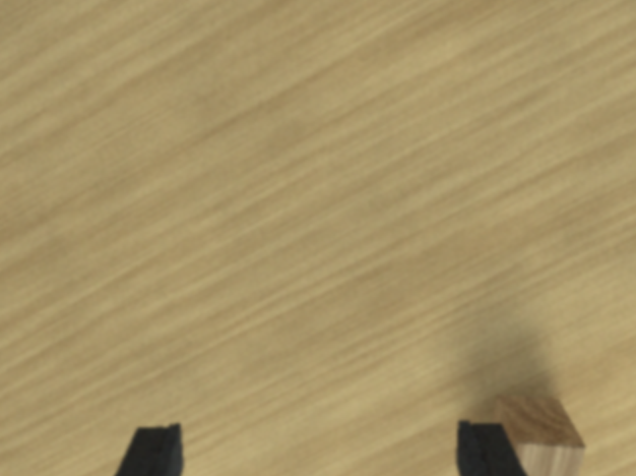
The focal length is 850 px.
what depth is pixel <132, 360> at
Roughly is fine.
30 cm
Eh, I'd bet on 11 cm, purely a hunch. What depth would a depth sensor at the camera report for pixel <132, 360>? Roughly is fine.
30 cm
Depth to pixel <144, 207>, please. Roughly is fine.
29 cm
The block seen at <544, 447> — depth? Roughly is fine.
28 cm
